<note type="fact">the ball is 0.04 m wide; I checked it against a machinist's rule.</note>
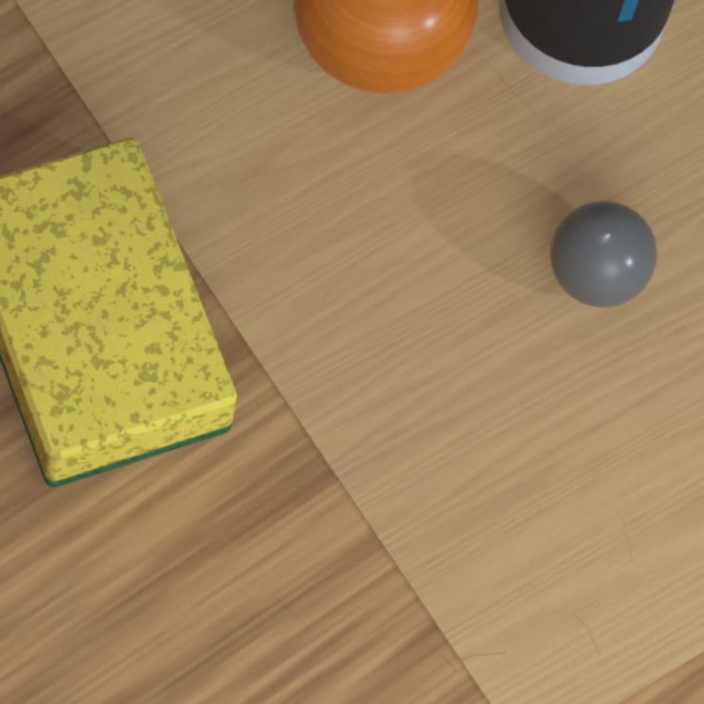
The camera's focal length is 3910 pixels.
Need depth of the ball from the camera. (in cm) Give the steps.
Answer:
Real size ≈ 4.0 cm (from the question)
Edge pixels: (554, 237), (653, 270)
Size in pixels = √((653 - 554)² + (270 - 237)²) = 104 px
Distance from the camera = focal length · real size / size in pixels = 3910 · 4.0 / 104 = 150.4 cm
